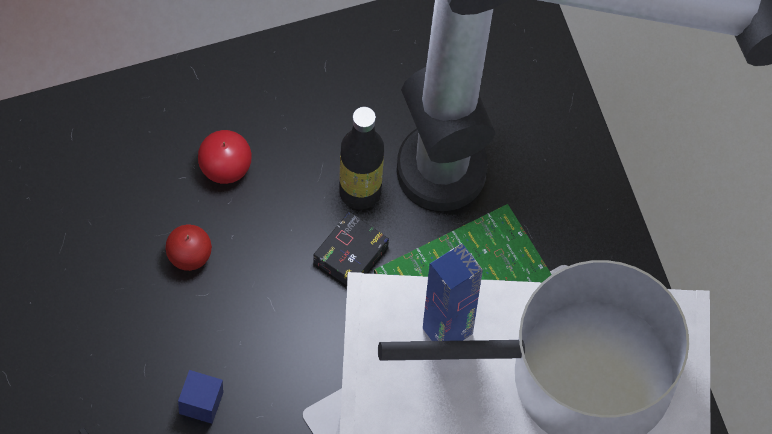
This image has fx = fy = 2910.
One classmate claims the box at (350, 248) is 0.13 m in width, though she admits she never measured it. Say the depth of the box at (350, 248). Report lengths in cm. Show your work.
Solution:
Real size ≈ 7.5 cm
Edge pixels: (330, 233), (371, 267)
Size in pixels = √((371 − 330)² + (267 − 233)²) = 53 px
Distance from the camera = focal length × real size / size in pixels = 2910 × 7.5 / 53 = 411.8 cm
